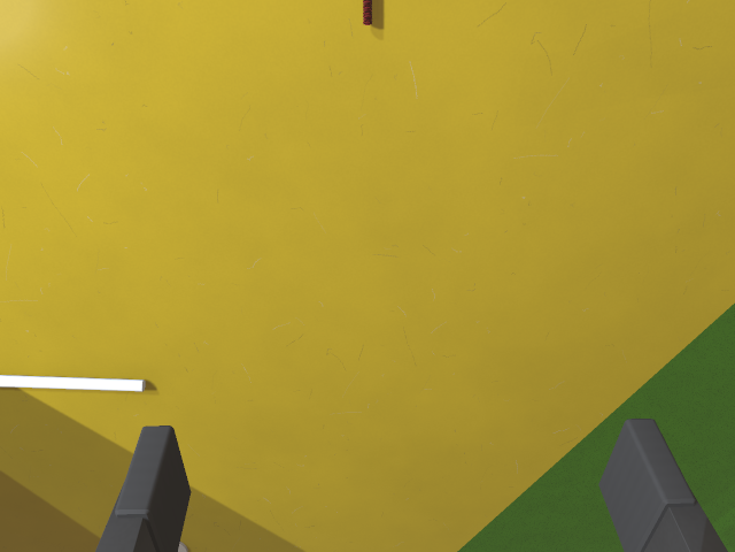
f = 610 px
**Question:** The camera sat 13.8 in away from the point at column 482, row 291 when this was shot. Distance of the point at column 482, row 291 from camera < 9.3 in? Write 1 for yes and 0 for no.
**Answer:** 0

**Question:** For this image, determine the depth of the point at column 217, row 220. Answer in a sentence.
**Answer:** That's 12.6 in.

